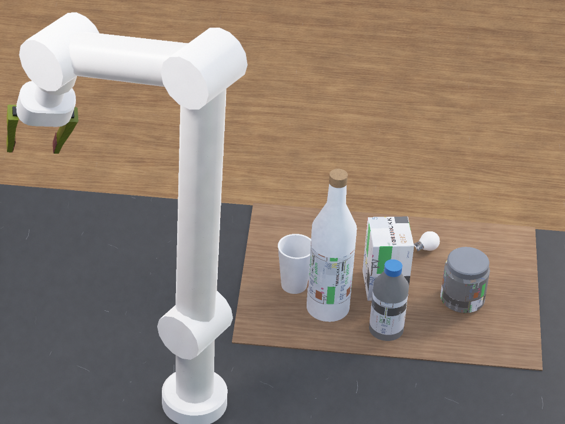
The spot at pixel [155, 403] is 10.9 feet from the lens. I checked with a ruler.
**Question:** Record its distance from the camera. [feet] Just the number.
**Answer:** 10.9

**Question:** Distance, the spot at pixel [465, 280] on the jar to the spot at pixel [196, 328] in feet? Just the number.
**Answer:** 2.2

